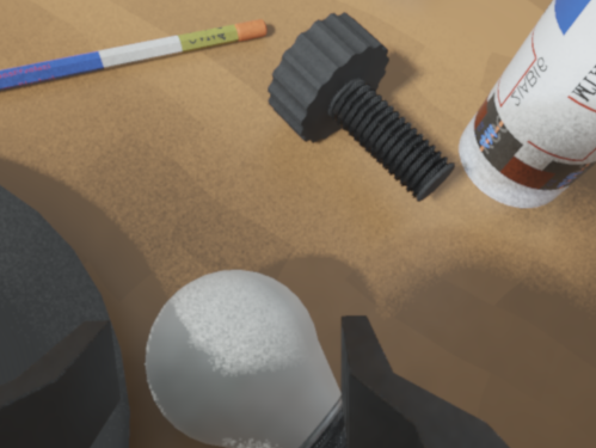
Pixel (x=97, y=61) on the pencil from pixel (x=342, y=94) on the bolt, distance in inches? 4.2 inches
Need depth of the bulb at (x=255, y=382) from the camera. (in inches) Around 4.8 inches.
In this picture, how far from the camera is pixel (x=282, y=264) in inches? Close to 7.4 inches.
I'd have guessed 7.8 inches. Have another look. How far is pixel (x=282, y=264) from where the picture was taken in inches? Maybe 7.4 inches.
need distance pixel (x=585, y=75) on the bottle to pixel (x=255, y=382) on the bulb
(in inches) It comes to 5.3 inches.
